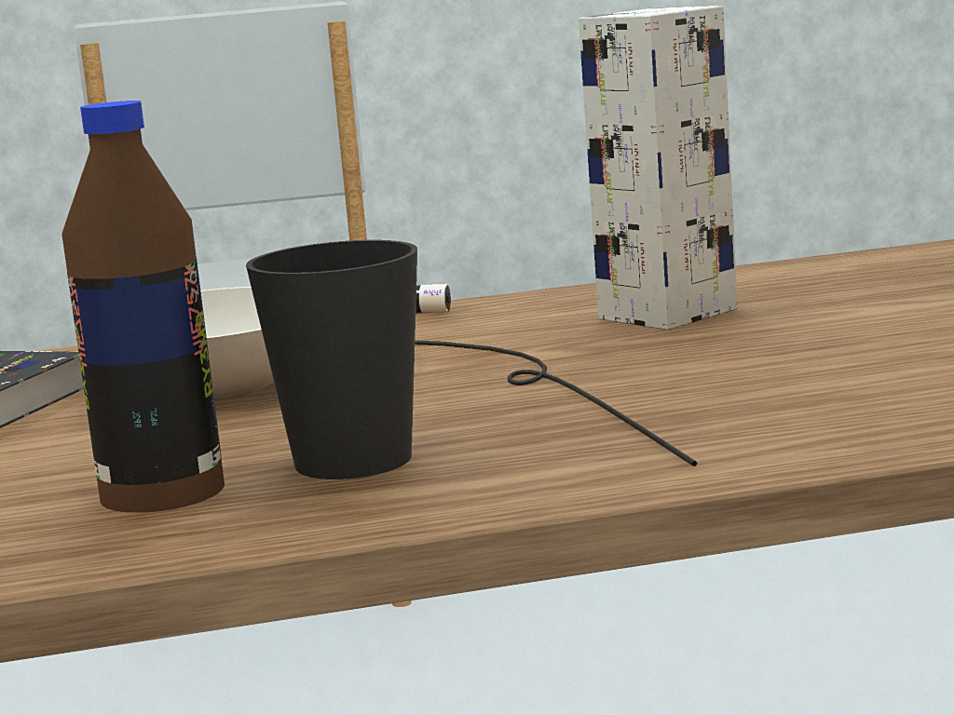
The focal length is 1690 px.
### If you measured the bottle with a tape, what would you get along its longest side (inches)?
The span of the bottle along its longest direction is 8.1 inches.

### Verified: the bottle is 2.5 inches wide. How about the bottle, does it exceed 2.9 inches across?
no

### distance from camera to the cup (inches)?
The cup has a depth from the camera of 33.5 inches.

